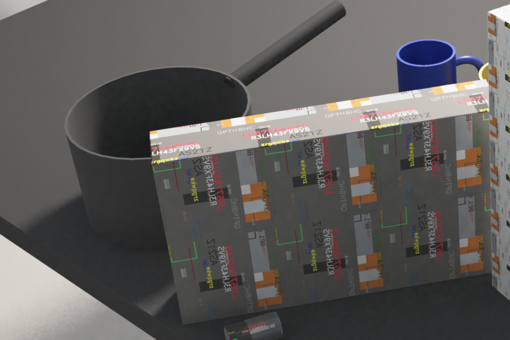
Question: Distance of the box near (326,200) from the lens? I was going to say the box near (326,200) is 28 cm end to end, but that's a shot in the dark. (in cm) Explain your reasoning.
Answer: Actual size ≈ 30.5 cm
Edges: (164, 228), (490, 177)
Size in pixels = √((490 − 164)² + (228 − 177)²) = 330 px
Focal length ≈ 1200 px
Distance = focal length × actual size ÷ size in pixels = 1200 × 30.5 ÷ 330 = 110.9 cm
